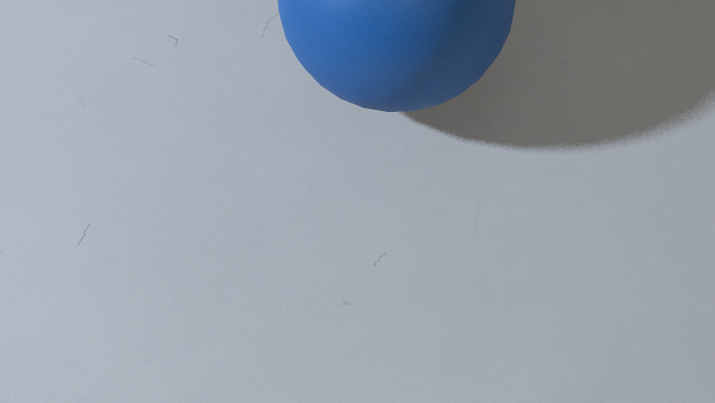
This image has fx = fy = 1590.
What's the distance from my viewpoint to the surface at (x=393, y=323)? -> 0.376 m
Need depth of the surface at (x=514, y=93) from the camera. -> 0.399 m
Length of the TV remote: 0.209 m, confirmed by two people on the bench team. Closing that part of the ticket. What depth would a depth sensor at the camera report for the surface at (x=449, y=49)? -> 0.357 m
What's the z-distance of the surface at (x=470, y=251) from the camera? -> 0.383 m
